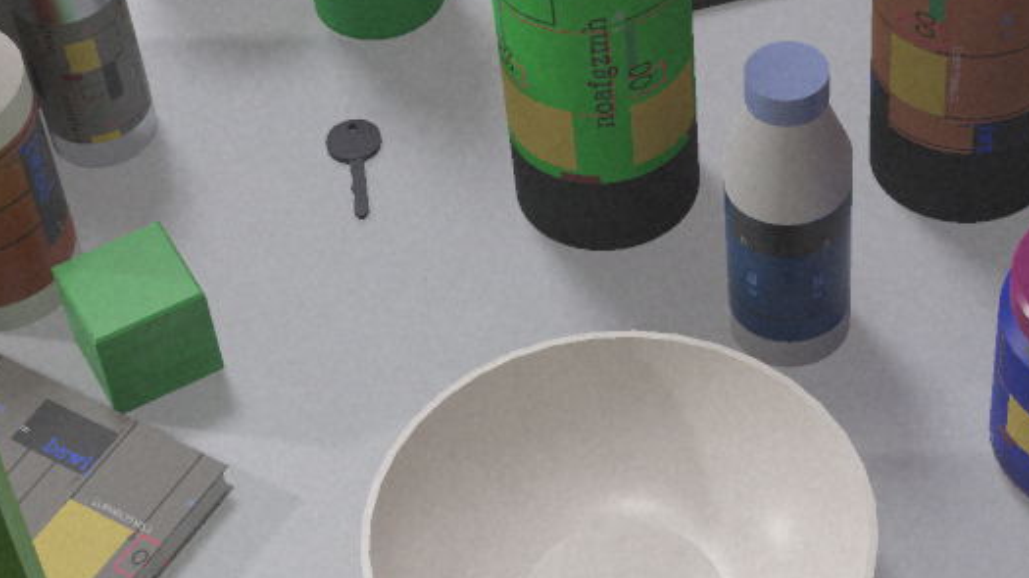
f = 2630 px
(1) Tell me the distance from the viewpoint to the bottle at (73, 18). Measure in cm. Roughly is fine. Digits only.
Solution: 107
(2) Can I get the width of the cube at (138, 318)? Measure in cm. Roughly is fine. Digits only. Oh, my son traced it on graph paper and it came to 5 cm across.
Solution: 5
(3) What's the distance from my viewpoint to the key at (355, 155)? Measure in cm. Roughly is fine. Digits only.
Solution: 108
